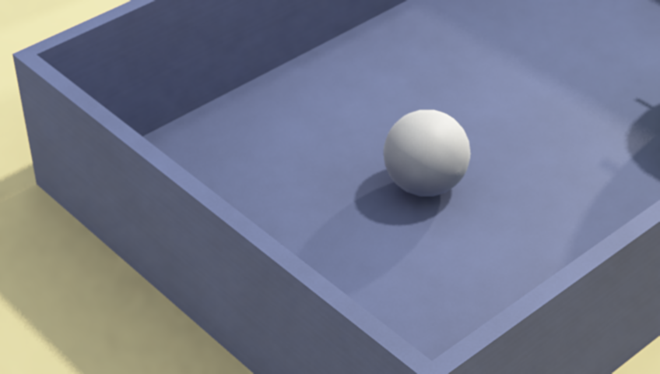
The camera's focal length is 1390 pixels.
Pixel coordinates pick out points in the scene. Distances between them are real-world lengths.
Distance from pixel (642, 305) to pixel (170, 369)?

about 7.6 in

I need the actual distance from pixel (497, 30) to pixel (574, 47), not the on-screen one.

about 1.7 in

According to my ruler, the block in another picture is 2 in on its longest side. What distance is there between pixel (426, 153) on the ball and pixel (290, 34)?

about 5.3 in

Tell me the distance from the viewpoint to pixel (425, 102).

about 27.6 in

